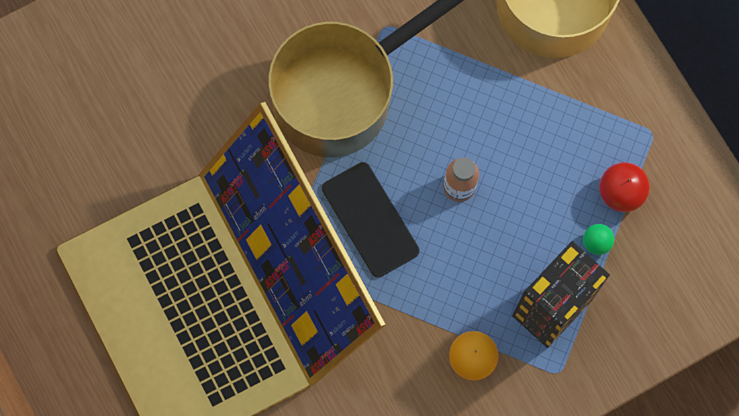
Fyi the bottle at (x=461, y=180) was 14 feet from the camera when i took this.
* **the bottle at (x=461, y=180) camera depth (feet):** 14
